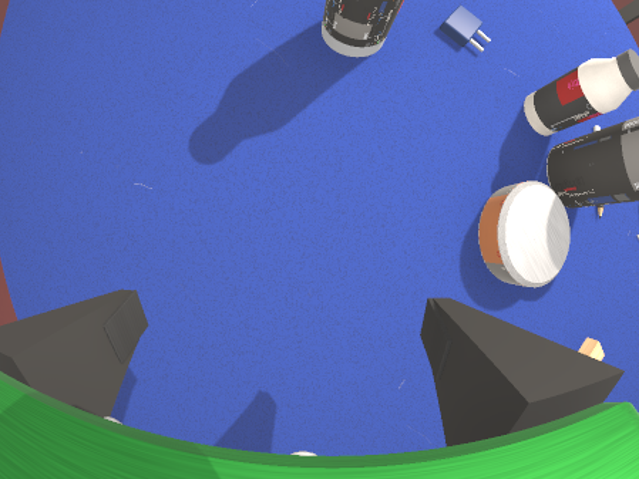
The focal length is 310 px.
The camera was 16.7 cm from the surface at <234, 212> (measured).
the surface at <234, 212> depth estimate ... 16.7 cm
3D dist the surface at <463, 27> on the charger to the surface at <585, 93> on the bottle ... 9.7 cm
